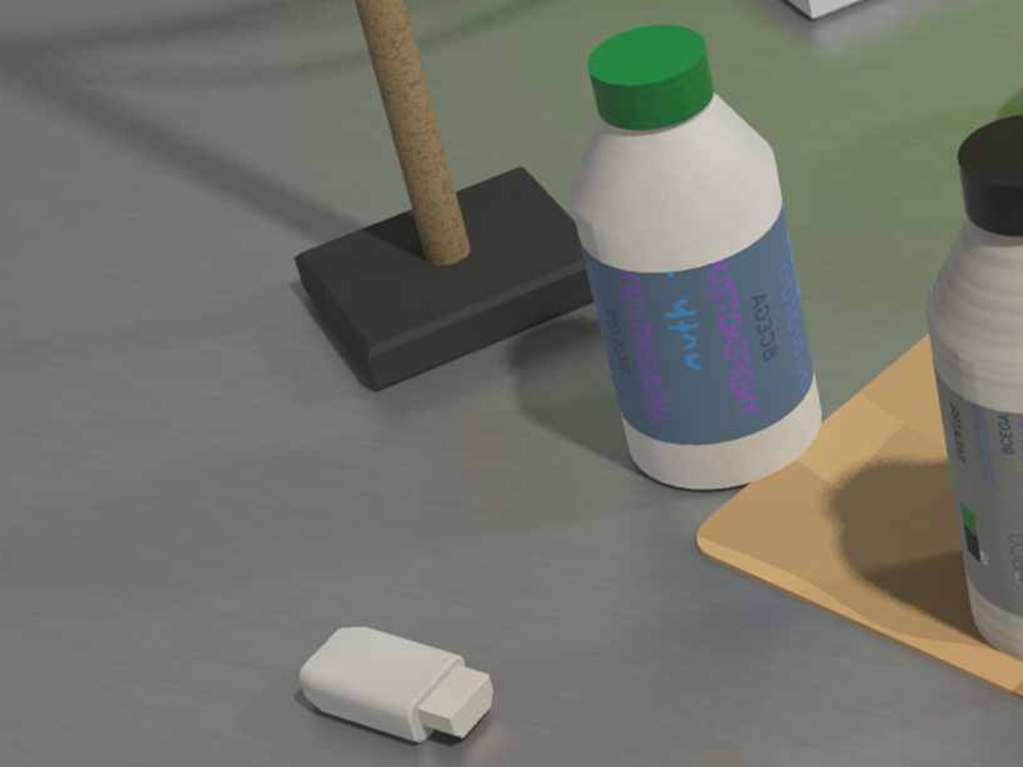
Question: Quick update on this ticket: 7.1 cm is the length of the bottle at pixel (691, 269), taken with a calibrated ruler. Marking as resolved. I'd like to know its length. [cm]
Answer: 7.1 cm.

